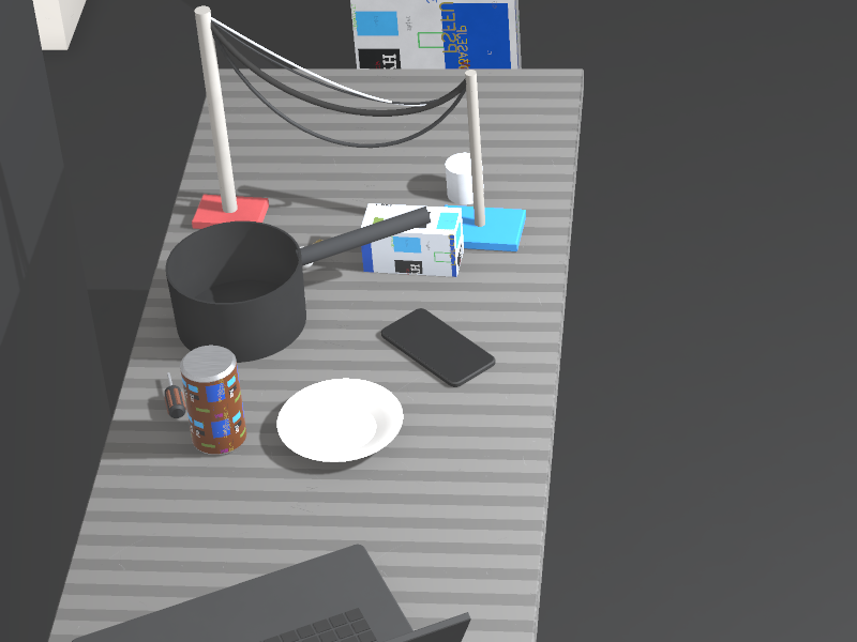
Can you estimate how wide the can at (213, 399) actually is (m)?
0.06 m
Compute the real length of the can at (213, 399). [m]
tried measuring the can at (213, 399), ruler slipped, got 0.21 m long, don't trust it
0.13 m
